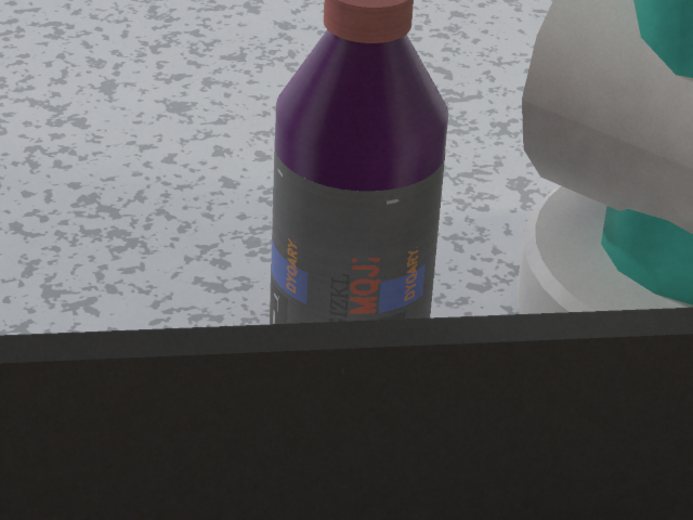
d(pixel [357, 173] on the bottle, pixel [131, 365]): 22 centimeters
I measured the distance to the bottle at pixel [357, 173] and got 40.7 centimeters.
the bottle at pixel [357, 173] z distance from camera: 40.7 centimeters
